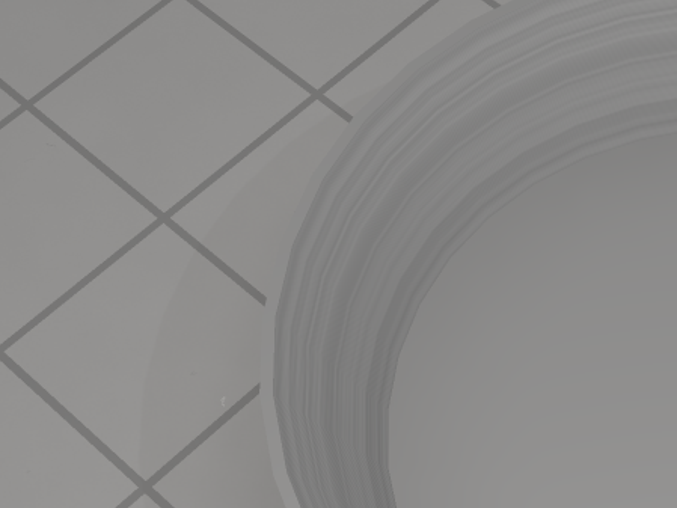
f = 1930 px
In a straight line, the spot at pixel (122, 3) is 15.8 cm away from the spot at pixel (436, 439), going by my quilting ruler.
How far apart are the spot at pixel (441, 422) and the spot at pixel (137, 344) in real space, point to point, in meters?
About 0.075 metres.
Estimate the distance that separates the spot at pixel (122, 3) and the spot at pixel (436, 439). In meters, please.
0.158 metres.
